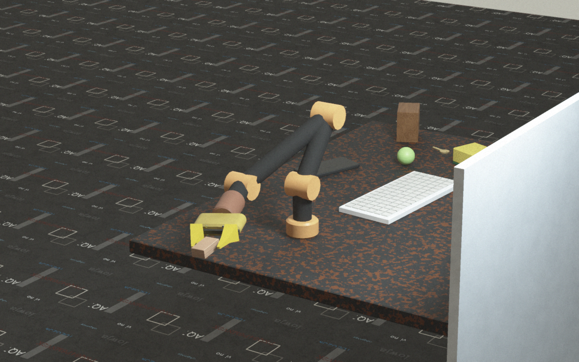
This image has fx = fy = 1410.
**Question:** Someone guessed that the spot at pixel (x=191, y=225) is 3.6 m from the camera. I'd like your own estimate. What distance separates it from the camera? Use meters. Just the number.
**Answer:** 2.7

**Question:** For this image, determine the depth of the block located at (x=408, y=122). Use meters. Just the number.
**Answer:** 3.5

